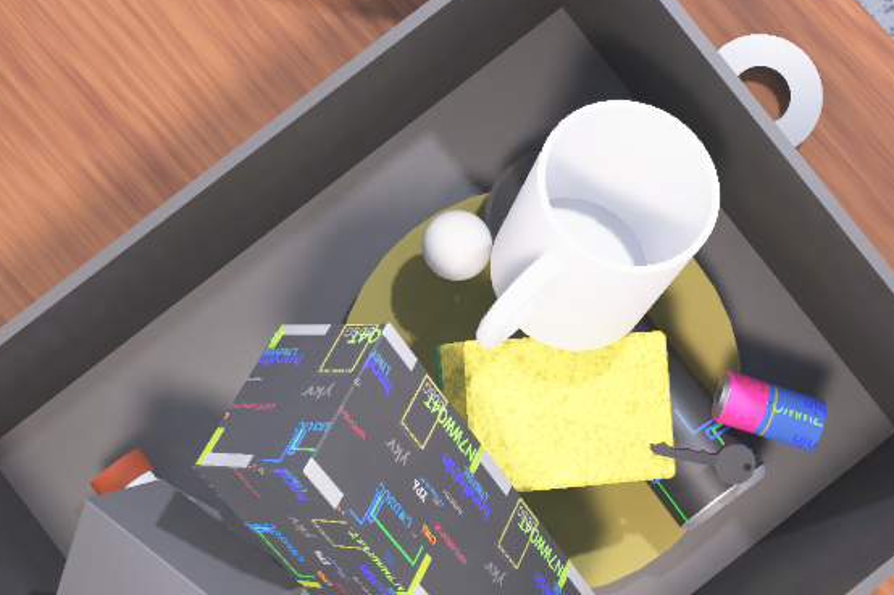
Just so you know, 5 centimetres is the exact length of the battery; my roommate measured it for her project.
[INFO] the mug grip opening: 7 centimetres
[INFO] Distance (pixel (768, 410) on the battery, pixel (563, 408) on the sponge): 10 centimetres
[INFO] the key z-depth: 74 centimetres
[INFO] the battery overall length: 5 centimetres
